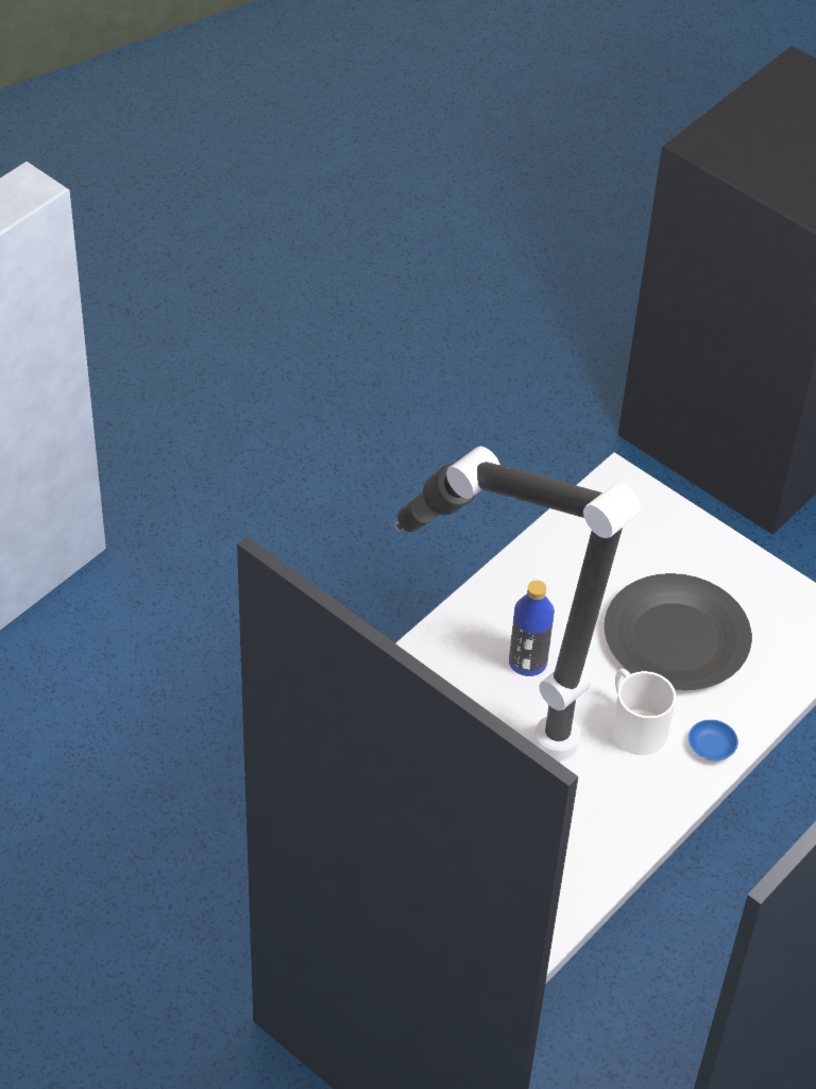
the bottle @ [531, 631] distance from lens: 3.68 m.
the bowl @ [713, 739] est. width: 0.08 m.
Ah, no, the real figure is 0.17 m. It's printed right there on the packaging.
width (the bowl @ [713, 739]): 0.17 m.
